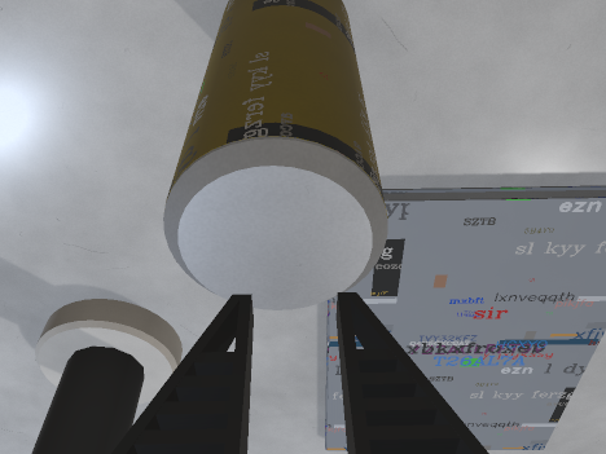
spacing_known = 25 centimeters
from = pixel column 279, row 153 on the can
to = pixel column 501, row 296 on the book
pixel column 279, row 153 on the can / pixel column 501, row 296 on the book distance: 25 centimeters.
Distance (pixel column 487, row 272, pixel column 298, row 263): 21 centimeters.
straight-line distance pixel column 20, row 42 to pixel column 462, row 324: 28 centimeters.
